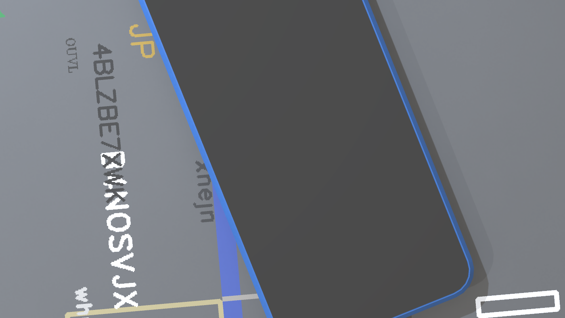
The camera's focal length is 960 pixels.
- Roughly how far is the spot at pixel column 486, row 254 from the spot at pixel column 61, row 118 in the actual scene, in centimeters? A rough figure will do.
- About 15 centimeters.
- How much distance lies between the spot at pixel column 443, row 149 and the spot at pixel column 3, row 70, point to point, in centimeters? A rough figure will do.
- About 15 centimeters.
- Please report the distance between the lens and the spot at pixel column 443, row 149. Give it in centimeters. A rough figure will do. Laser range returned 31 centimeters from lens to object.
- 31 centimeters.
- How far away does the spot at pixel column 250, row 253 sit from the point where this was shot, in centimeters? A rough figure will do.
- About 30 centimeters.
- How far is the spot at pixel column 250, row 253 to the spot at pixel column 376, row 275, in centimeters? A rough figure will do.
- About 4 centimeters.
